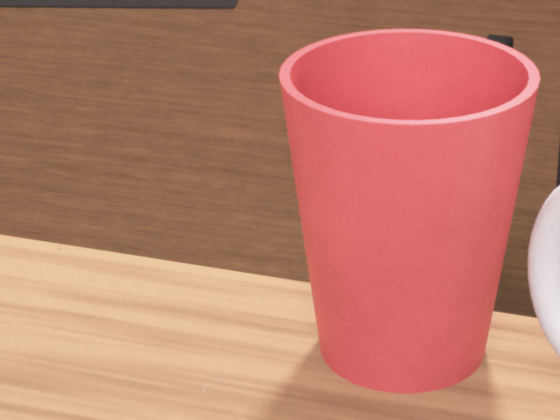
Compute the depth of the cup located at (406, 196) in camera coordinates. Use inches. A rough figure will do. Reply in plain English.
15 in or so.
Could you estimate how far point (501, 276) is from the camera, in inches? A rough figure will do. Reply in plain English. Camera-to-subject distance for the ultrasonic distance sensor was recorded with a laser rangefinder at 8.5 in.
It's about 84 in away.
